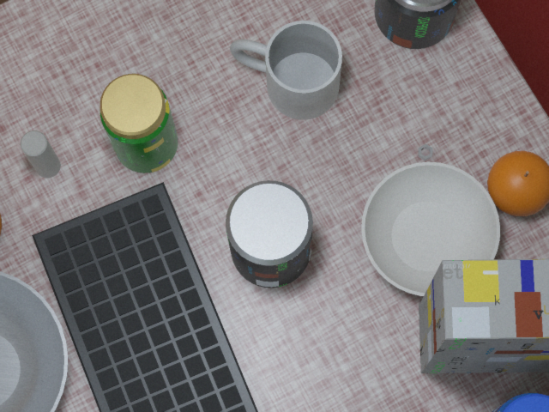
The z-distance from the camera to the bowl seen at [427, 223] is 126.6 cm.
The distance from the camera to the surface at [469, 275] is 104.8 cm.
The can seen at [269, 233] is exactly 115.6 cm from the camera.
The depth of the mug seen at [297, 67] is 130.4 cm.
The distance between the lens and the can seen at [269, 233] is 115.6 cm.
